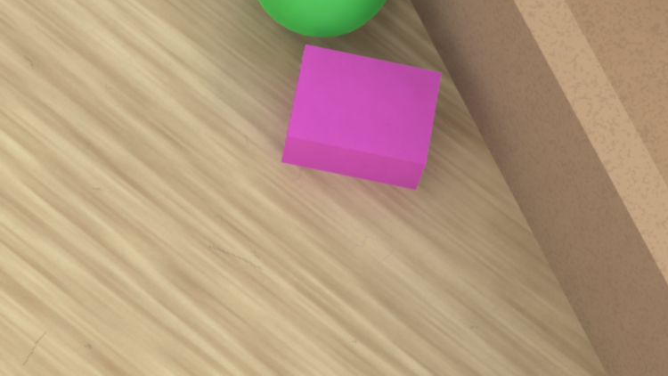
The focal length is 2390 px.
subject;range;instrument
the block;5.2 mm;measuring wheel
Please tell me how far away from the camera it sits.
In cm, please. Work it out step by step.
5.2 mm can't be right, so I'll go by the picture.
True size ≈ 4.0 cm
Endpoints: (293, 103), (430, 131)
Size in the image = sqrt((430 - 293)^2 + (131 - 103)^2) = 140 px
Distance from the camera = focal length * true size / size in the image = 2390 * 4.0 / 140 = 68.3 cm
